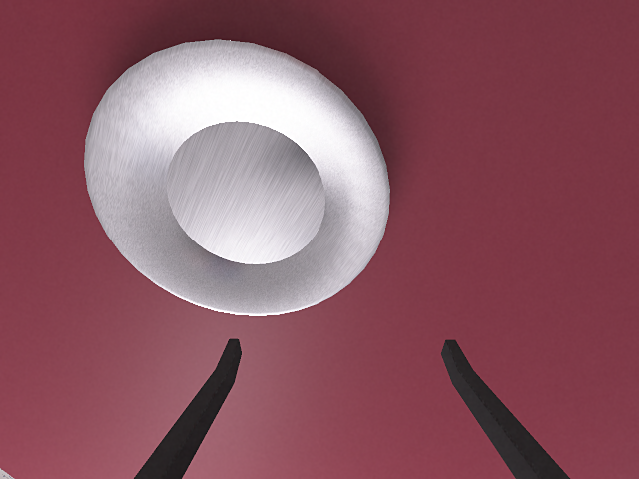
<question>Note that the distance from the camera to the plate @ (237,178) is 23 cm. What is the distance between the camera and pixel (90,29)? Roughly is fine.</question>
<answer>18 cm</answer>
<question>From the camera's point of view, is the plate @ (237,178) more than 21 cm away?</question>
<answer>Yes</answer>
